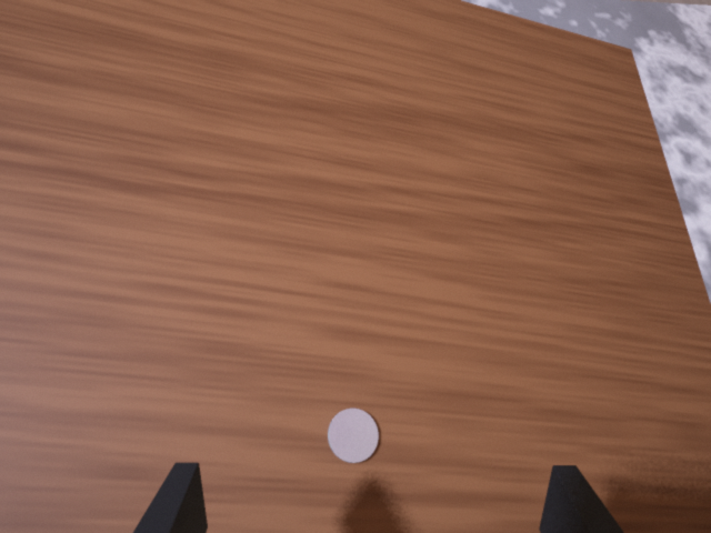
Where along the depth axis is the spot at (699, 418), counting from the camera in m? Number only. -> 0.219
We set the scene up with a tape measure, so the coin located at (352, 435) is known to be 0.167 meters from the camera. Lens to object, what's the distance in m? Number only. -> 0.167
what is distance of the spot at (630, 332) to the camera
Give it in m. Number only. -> 0.221
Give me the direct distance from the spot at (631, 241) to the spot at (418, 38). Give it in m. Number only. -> 0.163
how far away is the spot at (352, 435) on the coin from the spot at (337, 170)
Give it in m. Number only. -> 0.116
